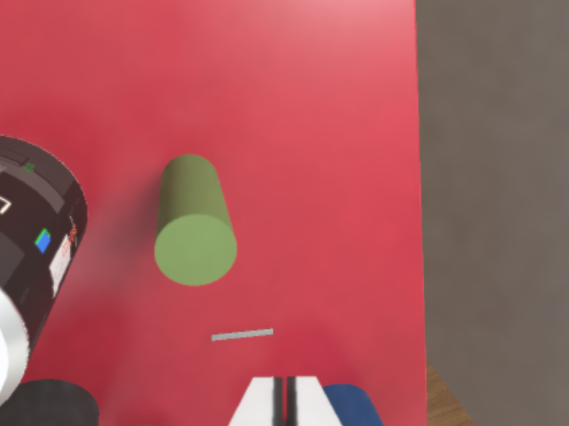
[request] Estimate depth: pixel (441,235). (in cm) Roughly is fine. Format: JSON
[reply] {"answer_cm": 96}
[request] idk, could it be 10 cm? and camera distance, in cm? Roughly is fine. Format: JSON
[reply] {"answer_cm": 96}
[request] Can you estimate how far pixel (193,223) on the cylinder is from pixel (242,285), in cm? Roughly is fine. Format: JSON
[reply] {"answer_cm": 12}
